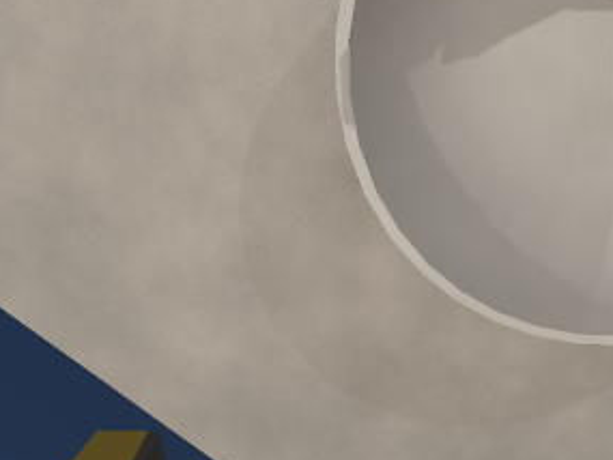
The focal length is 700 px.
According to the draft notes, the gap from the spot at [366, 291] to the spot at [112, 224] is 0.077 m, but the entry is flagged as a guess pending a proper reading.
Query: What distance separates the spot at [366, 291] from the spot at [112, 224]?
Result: 0.09 m
